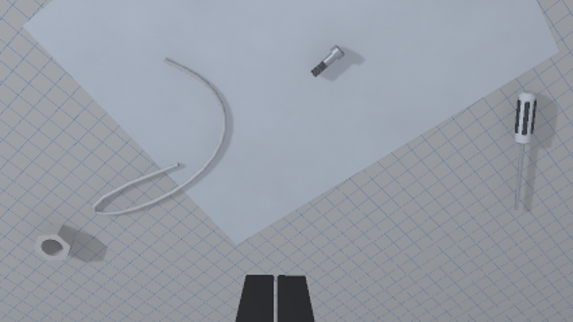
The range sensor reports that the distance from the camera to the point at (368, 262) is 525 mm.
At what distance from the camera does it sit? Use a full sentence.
The point at (368, 262) has a depth from the camera of 525 mm.
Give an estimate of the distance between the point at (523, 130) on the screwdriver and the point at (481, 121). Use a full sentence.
A string stretched from the point at (523, 130) on the screwdriver to the point at (481, 121) would measure 35 mm.
